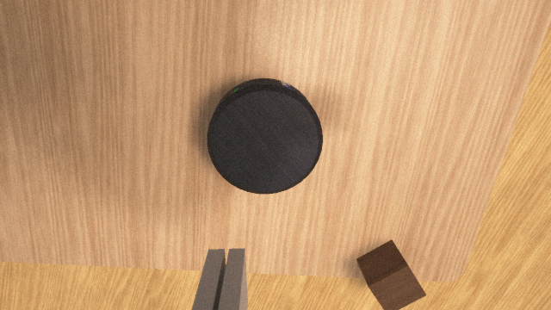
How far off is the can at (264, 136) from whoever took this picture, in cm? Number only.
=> 25.8
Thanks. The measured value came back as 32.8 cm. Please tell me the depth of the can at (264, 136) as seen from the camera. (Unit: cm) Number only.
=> 32.8
